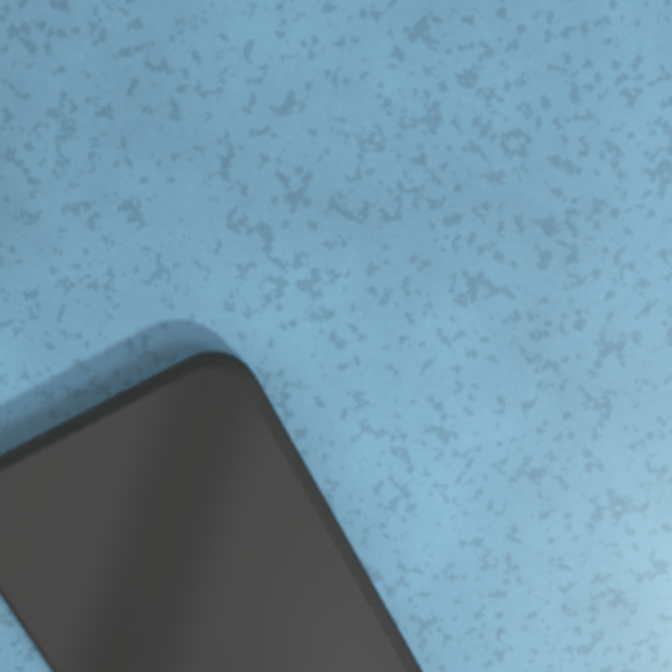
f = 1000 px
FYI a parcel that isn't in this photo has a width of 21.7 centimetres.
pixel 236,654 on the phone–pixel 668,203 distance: 13.5 centimetres
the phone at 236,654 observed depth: 22.3 centimetres
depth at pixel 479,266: 21.2 centimetres
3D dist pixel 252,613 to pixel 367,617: 2.5 centimetres
